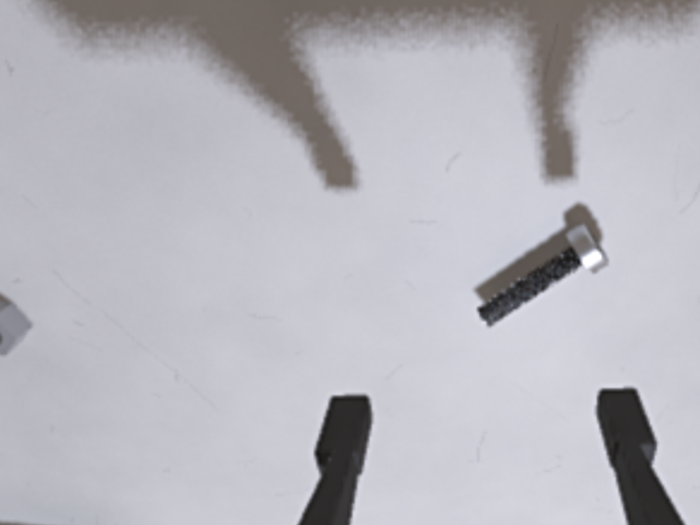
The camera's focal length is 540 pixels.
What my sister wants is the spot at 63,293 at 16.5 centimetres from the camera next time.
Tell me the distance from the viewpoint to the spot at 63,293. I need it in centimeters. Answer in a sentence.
It's roughly 20.3 centimetres from the lens.
